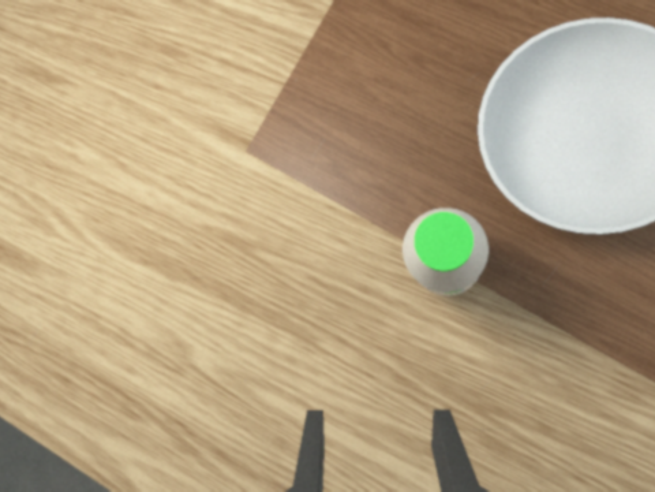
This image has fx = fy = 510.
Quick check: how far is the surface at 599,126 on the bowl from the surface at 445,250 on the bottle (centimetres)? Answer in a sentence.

The straight-line distance between the surface at 599,126 on the bowl and the surface at 445,250 on the bottle is 18.7 cm.

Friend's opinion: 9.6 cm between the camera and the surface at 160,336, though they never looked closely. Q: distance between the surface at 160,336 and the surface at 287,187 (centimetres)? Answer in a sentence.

Measured in 3D, the distance from the surface at 160,336 to the surface at 287,187 is 16.3 cm.

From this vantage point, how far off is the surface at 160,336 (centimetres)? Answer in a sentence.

The distance between the lens and the surface at 160,336 is 42.9 cm.

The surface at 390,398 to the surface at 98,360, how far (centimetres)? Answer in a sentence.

As the crow flies, the surface at 390,398 to the surface at 98,360 is 25 cm.

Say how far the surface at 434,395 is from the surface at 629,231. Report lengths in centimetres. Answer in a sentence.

The distance from the surface at 434,395 to the surface at 629,231 is 17.7 cm.

